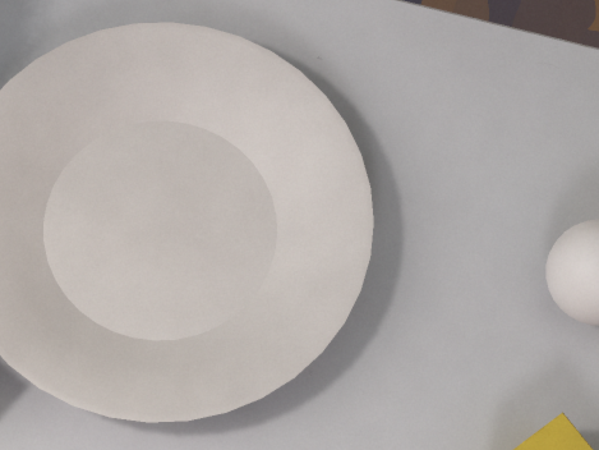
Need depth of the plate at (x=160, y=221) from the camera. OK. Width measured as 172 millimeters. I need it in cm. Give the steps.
Actual size = 17.2 cm, as given
Opposite edges: (14, 367), (305, 76)
Size in the image = sqrt((305 - 14)^2 + (367 - 76)^2) = 412 px
Focal length ≈ 1500 px
Distance = focal length * actual size / size in the image = 1500 * 17.2 / 412 = 62.6 cm
